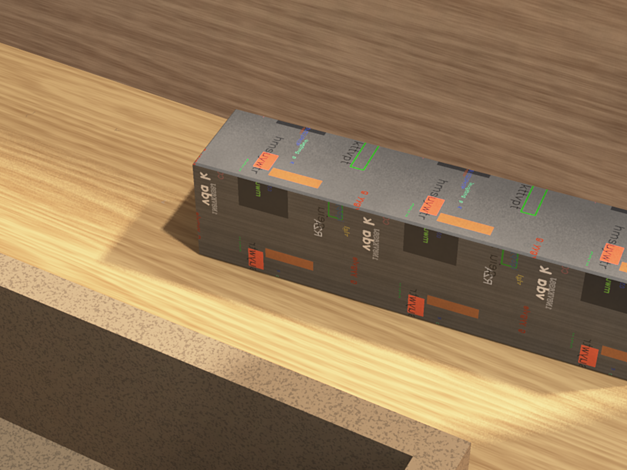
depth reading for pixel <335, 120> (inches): 29.1
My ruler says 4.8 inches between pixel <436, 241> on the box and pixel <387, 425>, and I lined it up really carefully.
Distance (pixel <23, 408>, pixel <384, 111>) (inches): 11.9
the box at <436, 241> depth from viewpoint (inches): 20
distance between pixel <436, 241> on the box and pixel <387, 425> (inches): 4.8
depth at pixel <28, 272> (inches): 17.7
